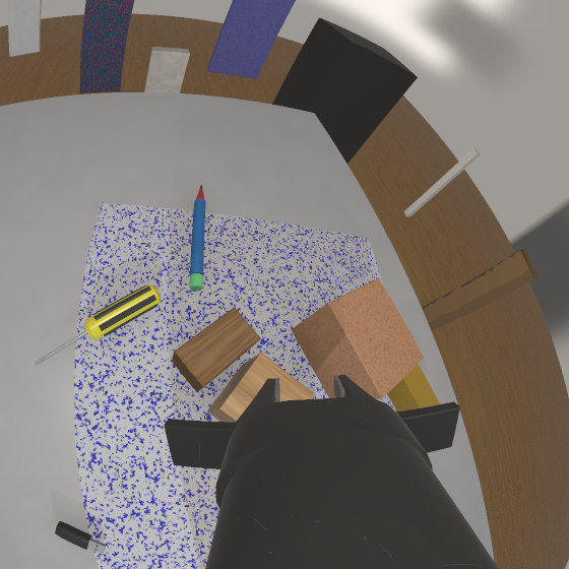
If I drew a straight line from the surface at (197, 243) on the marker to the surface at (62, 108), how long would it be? approx. 30.2 cm
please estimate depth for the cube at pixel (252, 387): approx. 18.3 cm
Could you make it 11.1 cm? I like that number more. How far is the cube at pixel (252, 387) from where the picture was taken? approx. 18.3 cm
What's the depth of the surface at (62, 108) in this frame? approx. 26.8 cm
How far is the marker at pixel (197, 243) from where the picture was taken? approx. 25.6 cm
